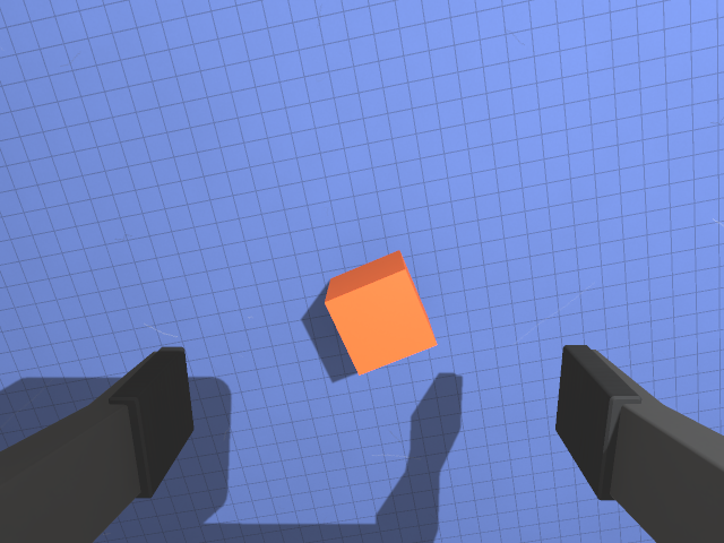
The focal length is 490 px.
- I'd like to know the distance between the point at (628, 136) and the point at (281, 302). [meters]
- about 0.137 metres
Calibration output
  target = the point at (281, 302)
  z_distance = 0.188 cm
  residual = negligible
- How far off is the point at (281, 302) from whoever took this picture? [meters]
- Roughly 0.188 metres. The 0.188 cm figure must have the wrong number or unit.
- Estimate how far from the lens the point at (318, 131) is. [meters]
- about 0.171 metres
